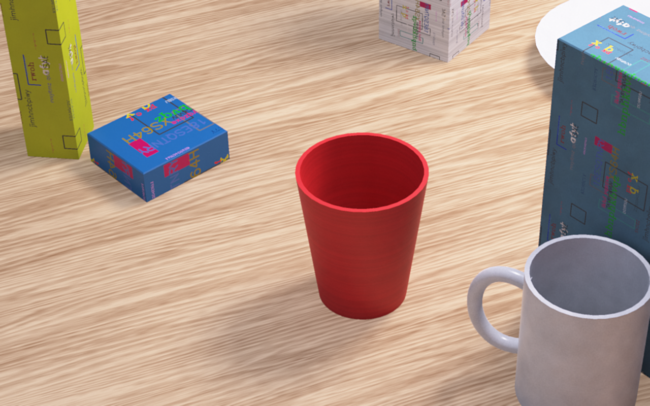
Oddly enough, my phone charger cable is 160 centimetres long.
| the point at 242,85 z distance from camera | 120 centimetres |
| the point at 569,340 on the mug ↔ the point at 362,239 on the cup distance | 15 centimetres |
